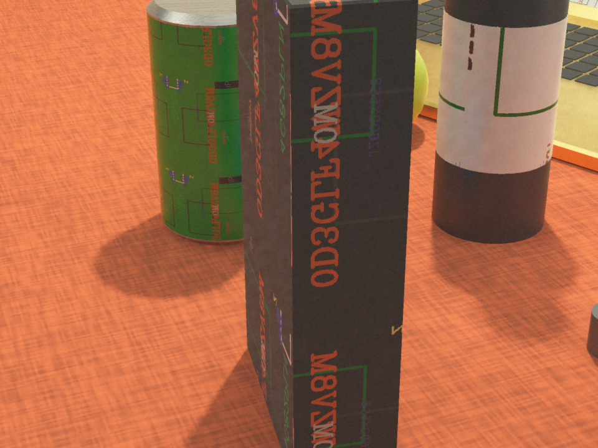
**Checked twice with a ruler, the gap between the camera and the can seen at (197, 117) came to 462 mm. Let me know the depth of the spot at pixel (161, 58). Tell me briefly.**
459 mm from the camera.

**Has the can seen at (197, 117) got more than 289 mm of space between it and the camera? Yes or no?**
Yes

